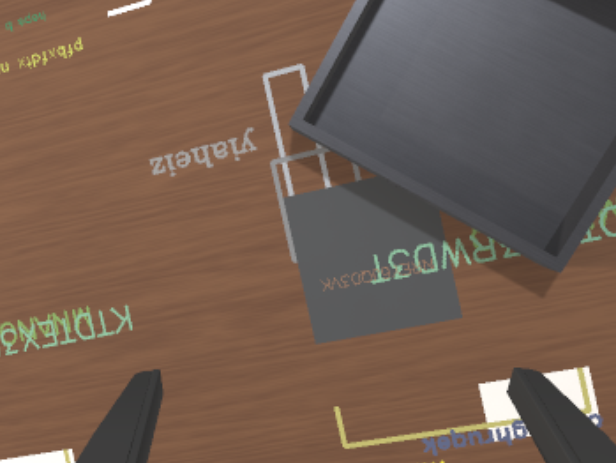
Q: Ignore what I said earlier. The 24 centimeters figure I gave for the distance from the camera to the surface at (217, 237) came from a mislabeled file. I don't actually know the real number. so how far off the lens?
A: 23.7 centimeters from the camera.
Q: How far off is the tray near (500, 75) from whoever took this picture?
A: Around 22 centimeters.
